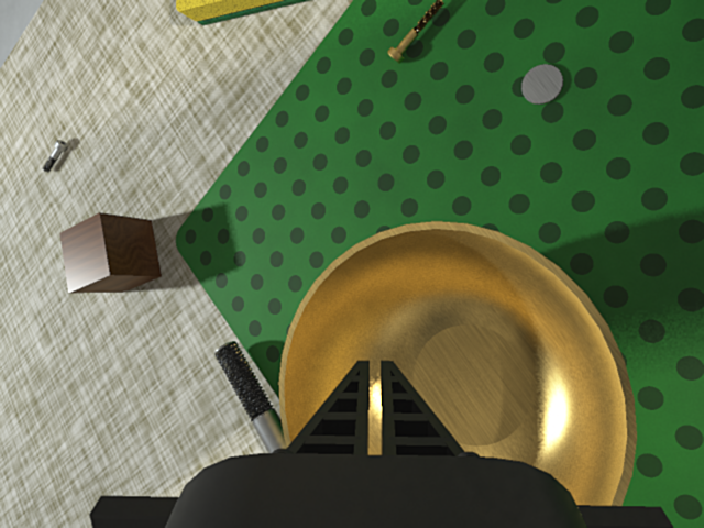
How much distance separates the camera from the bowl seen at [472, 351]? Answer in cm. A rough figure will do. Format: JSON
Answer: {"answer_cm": 27}
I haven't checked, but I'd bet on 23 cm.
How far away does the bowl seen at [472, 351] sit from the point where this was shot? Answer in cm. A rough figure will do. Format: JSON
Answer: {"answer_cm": 27}
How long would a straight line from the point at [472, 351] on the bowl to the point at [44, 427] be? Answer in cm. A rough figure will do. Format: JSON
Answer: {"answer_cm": 36}
